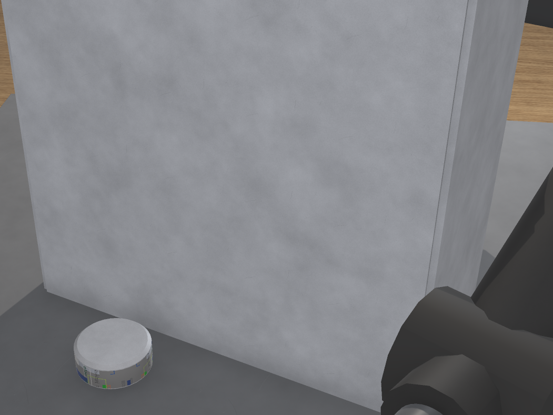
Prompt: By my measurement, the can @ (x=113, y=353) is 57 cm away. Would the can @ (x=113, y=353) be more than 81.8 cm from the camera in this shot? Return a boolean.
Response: false

